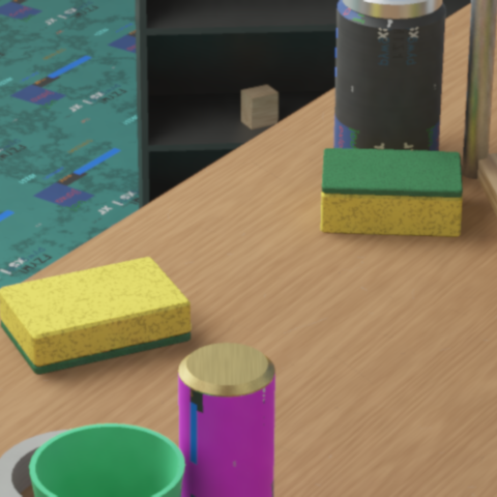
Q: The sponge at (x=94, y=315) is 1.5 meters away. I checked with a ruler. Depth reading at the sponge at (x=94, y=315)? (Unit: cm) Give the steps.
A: Depth = 150.0 cm, as given
There's nothing to calculate: the depth is 150.0 cm.
